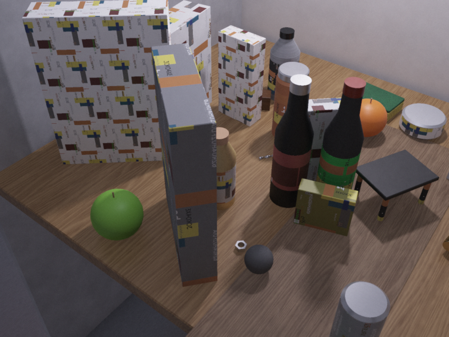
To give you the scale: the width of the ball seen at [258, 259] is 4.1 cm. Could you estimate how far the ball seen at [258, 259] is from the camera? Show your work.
True span ≈ 4.1 cm, as given
Endpoints: (248, 269), (269, 249)
Span in the image = √((269 - 248)² + (269 - 249)²) = 29 px
Focal length ≈ 480 px
Depth = focal length × true span / span in the image = 480 × 4.1 / 29 = 67.9 cm
